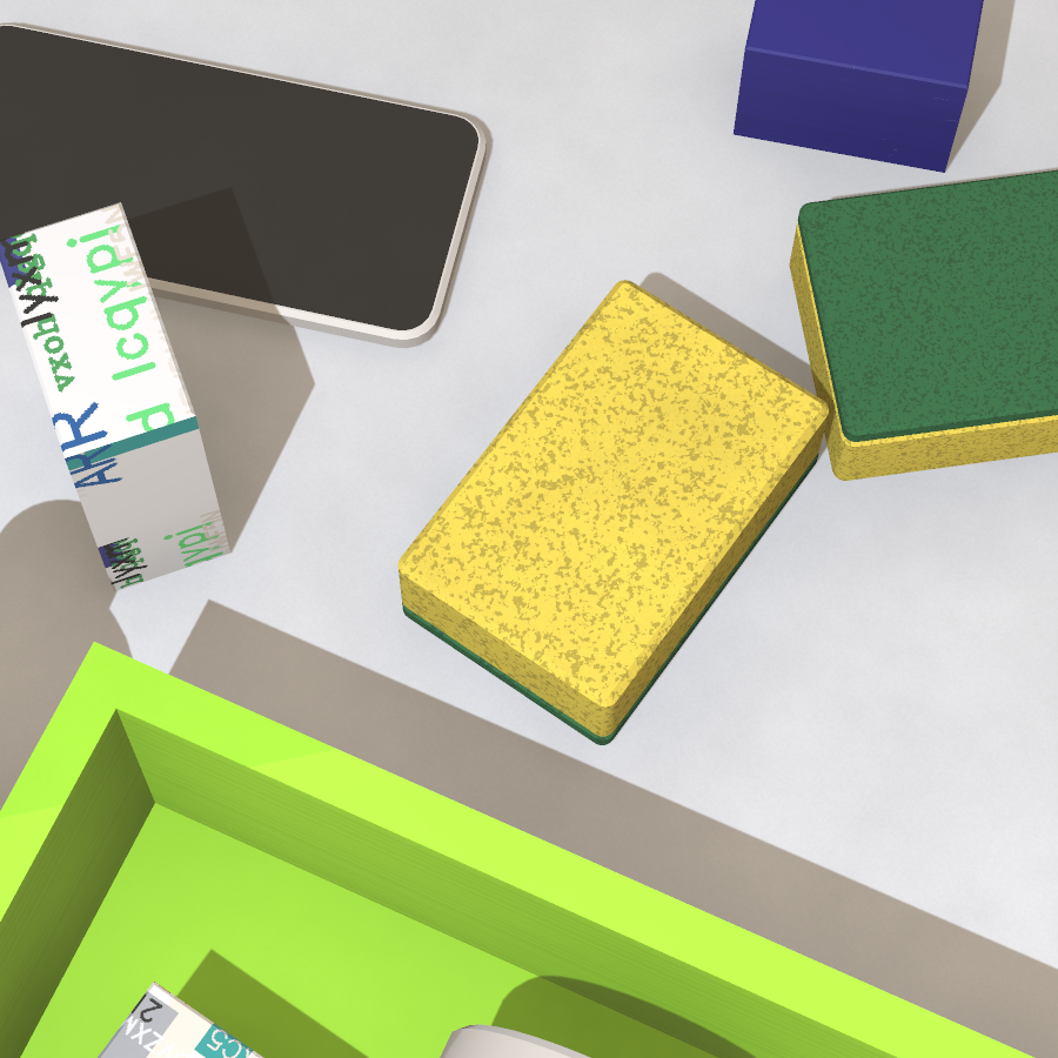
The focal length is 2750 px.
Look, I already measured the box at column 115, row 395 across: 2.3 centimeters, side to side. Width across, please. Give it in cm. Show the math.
Physical size = 2.3 cm (given)
No estimate is needed, so the answer is 2.3 cm.
